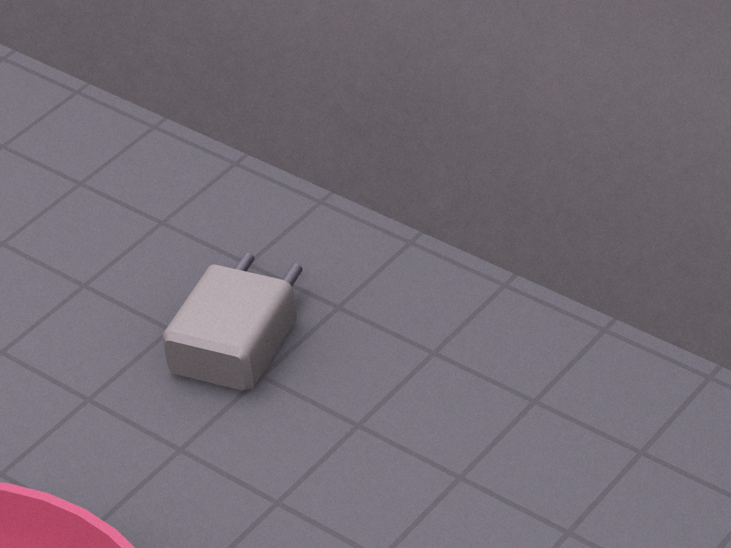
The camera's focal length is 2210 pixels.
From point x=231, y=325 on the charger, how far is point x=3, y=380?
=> 8.5 cm
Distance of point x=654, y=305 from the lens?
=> 100.3 cm
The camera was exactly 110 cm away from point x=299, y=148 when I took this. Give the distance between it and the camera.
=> 110 cm
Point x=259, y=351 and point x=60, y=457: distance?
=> 7.5 cm
